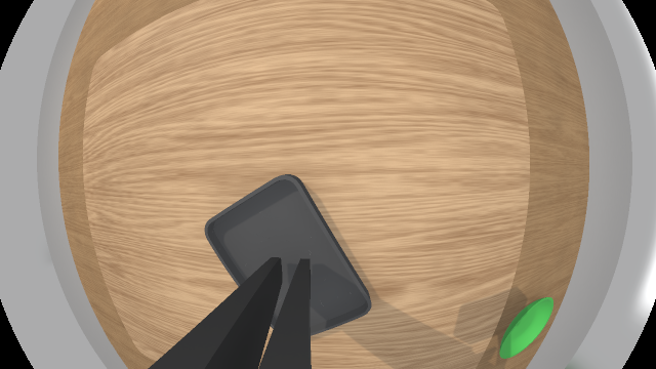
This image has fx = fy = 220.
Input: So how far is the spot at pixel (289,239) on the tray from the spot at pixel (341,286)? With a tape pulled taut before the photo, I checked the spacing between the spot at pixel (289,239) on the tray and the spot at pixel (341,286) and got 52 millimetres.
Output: 52 millimetres
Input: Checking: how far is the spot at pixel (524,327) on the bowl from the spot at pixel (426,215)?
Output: approx. 239 millimetres
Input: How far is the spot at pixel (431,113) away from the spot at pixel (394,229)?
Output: approx. 86 millimetres
